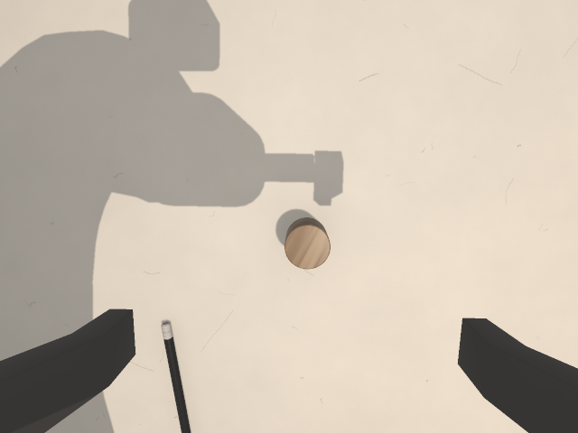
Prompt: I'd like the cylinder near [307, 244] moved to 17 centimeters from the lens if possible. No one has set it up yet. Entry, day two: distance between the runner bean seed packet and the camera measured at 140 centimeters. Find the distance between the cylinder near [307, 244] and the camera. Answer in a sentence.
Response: The range from the camera to the cylinder near [307, 244] is 22.5 centimeters.

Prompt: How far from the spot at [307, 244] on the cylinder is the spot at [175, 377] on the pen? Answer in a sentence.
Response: The 3D distance between the spot at [175, 377] on the pen and the spot at [307, 244] on the cylinder comes to 15.3 centimeters.

